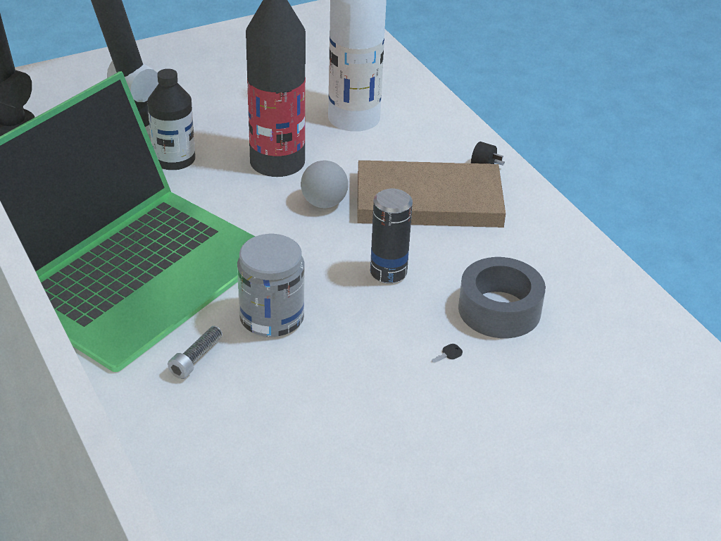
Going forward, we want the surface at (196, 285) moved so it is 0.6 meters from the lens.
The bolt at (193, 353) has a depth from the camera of 1.6 meters.
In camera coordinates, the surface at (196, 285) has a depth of 1.7 meters.
